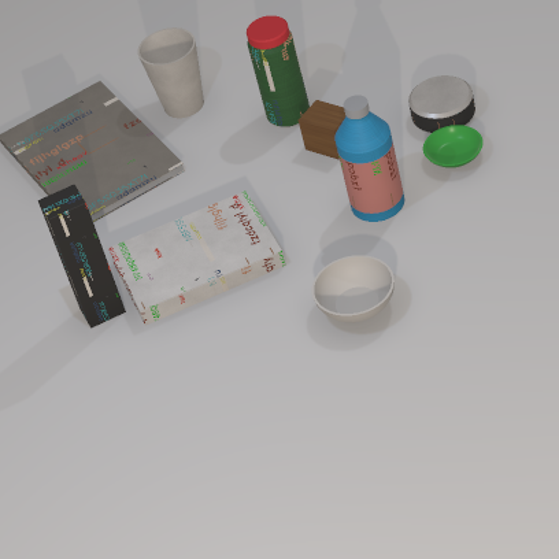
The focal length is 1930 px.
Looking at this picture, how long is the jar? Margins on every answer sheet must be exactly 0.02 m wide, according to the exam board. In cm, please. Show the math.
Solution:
Depth: about 254.5 cm
Edge pixels: (264, 16), (291, 125)
Size in pixels = sqrt((291 - 264)^2 + (125 - 16)^2) = 112 px
Real size = depth * size in pixels / focal length = 254.5 * 112 / 1930 = 14.8 cm
